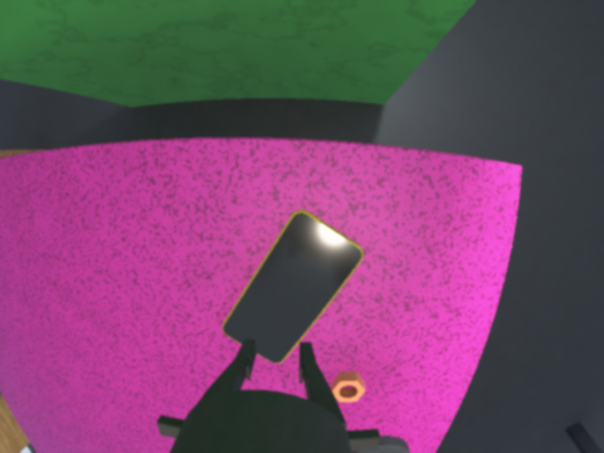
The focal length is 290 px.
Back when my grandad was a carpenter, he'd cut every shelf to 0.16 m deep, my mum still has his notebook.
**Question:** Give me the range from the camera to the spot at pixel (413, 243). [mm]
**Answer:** roughly 263 millimetres

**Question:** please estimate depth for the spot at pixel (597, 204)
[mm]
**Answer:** roughly 1024 millimetres

